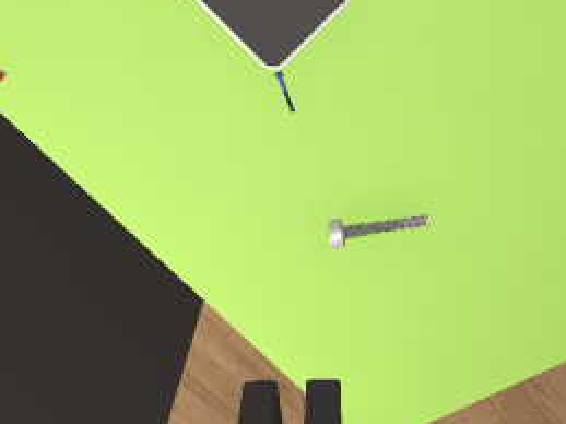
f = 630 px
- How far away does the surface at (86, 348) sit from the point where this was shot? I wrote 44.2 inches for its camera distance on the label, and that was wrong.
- About 32.7 inches
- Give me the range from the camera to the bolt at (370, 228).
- About 16.7 inches
